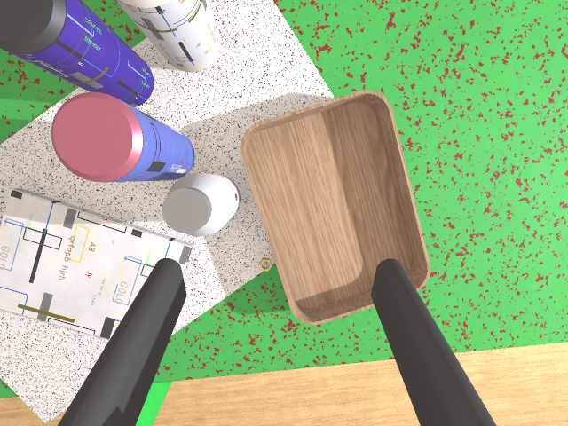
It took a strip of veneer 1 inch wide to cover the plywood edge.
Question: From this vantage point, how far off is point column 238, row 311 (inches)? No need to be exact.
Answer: Depth: 13 inches.

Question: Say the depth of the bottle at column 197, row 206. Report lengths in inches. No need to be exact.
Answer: 7 inches, roughly.

